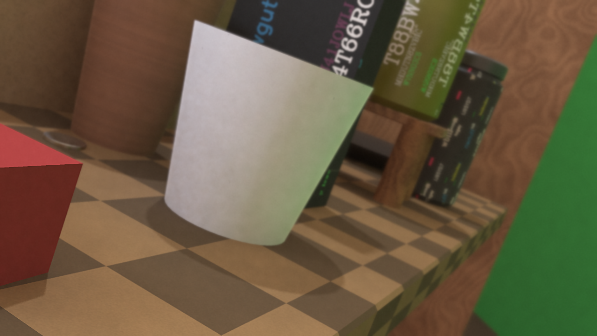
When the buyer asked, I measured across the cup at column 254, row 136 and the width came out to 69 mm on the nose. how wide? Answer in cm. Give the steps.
True span = 6.9 cm (as stated)
No estimate is needed, so the answer is 6.9 cm.
